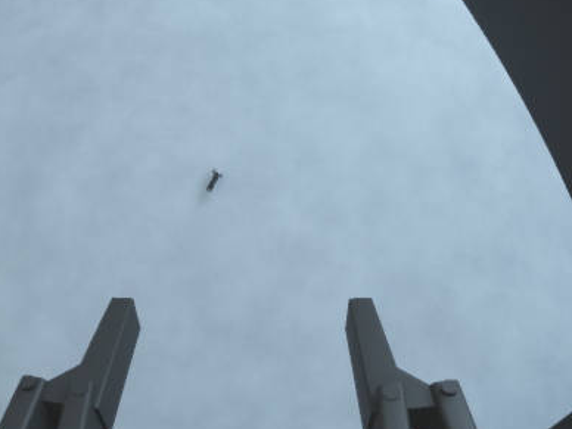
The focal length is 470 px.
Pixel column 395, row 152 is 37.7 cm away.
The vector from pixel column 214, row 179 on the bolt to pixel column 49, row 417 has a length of 26.9 cm.
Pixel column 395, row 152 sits 37.7 cm from the camera.
